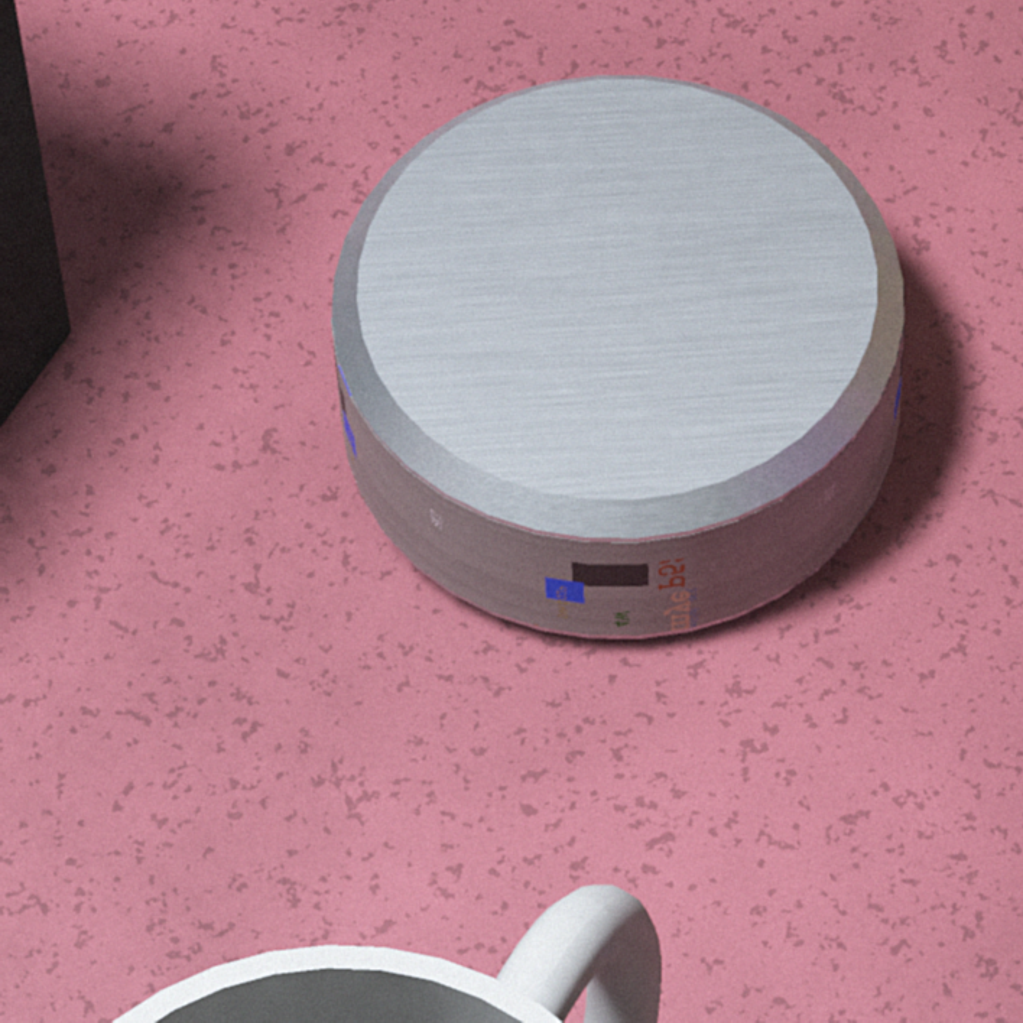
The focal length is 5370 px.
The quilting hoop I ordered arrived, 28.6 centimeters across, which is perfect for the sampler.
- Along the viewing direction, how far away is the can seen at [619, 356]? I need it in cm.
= 78.6
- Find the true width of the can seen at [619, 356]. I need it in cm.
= 8.3
